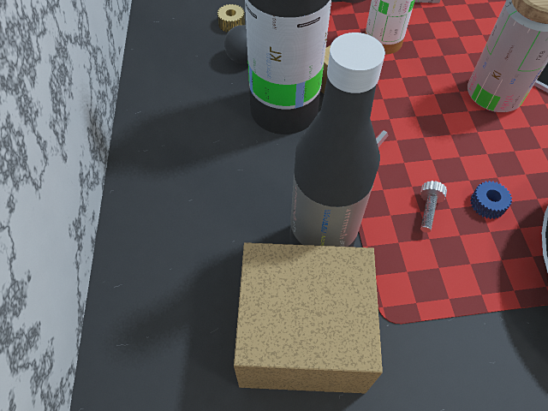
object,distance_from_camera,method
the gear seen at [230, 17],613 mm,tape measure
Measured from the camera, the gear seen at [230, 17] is 613 mm away.
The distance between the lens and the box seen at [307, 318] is 358 mm.
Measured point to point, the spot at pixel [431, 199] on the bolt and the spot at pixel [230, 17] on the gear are 333 mm apart.
